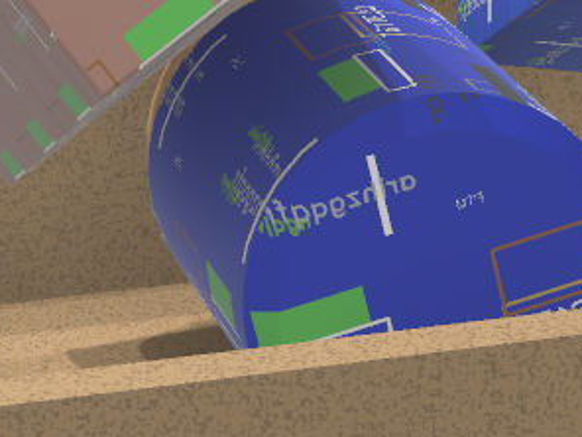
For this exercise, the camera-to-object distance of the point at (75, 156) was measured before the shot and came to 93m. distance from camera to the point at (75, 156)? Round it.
I think there's been a mix-up: it looks like 0.85m, not 93m.
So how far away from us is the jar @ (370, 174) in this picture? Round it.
About 0.72m.
